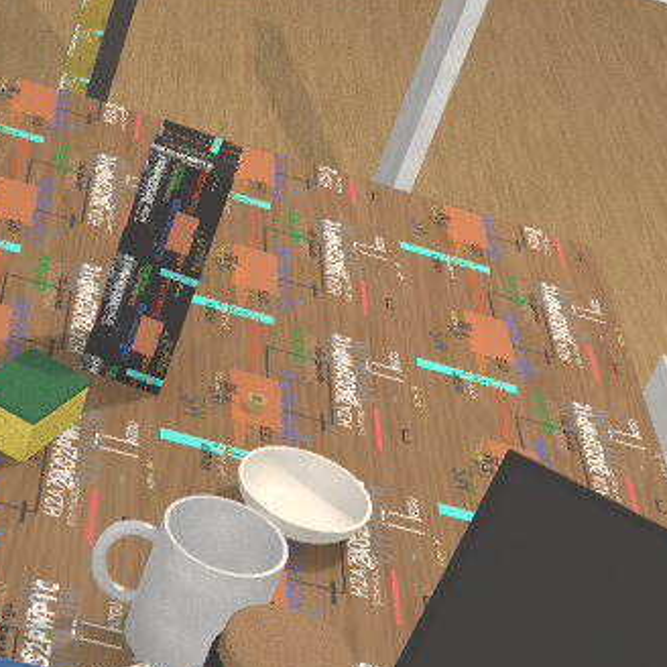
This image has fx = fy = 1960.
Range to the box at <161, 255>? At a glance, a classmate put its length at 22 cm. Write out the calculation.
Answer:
Actual span ≈ 21.0 cm
Edge pixels: (116, 378), (202, 133)
Span in the image = √((202 − 116)² + (378 − 133)²) = 260 px
Depth = focal length × actual span / span in the image = 1960 × 21.0 / 260 = 158.3 cm
